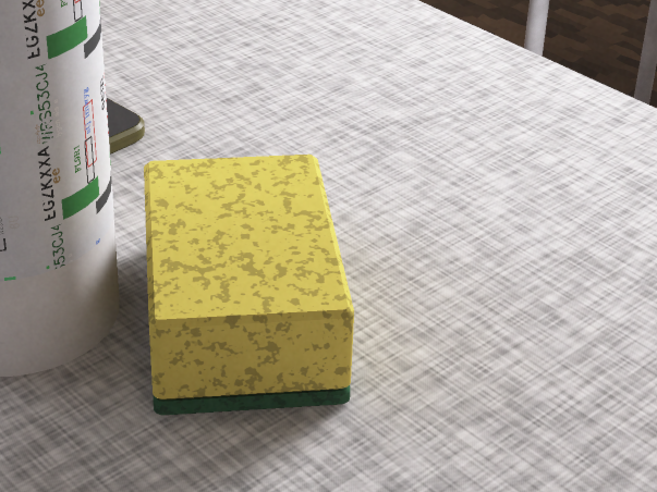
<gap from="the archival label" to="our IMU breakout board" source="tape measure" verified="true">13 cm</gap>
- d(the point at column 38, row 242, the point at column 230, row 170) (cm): 9.1
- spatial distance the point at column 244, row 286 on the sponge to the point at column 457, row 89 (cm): 23.4
